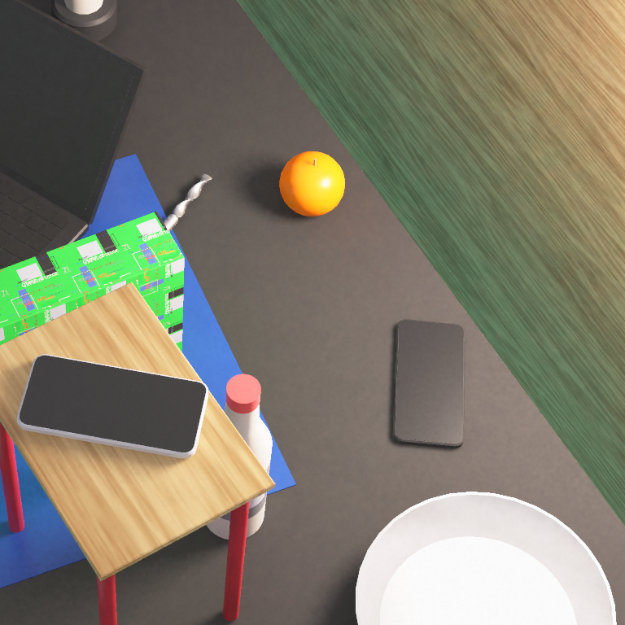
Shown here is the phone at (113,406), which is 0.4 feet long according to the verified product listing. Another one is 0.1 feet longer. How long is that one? 0.5 feet
